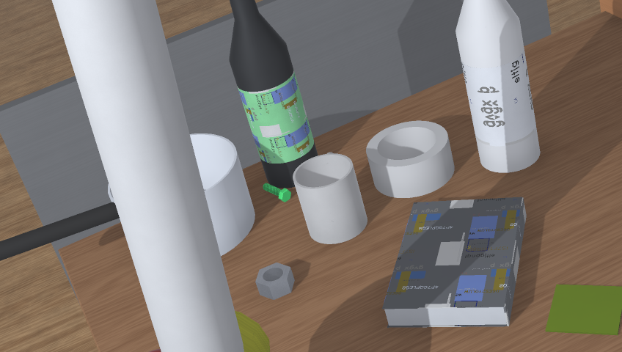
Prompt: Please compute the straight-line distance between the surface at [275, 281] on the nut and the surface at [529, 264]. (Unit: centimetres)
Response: 28.8 cm

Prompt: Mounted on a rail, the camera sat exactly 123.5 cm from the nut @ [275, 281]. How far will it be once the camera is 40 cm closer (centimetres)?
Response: 83.5 cm

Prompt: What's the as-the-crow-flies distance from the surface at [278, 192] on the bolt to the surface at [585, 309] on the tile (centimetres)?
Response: 46 cm

